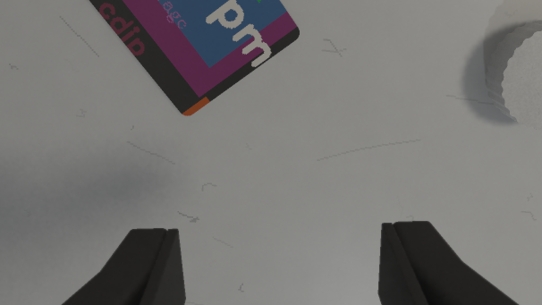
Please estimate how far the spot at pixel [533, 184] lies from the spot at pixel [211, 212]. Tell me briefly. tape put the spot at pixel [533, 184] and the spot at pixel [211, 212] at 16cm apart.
No need to estimate: it's 16cm.
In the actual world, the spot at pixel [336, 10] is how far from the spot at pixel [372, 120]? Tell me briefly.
Straight line: 5.3cm.
